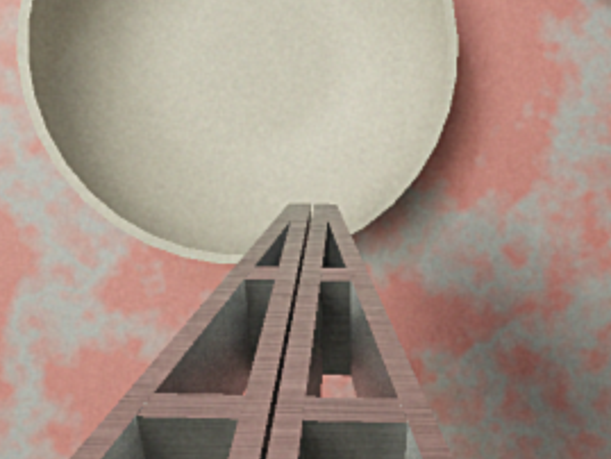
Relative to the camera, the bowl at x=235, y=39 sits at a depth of 19.3 cm.
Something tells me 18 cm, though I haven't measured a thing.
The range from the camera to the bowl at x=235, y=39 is 19.3 cm.
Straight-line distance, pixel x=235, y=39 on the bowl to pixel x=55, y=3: 5.8 cm.
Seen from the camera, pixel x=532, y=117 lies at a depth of 20.4 cm.
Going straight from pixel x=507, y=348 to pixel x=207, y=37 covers 16.5 cm.
